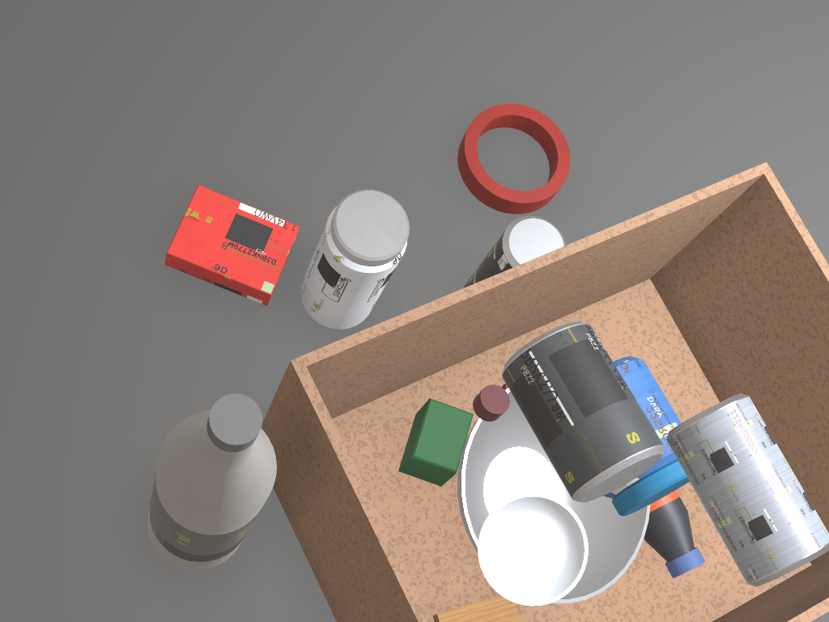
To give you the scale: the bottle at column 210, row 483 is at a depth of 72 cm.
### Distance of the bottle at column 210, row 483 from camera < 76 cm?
yep

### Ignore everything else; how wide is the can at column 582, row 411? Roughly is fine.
7 cm

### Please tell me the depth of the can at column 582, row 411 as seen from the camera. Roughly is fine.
80 cm

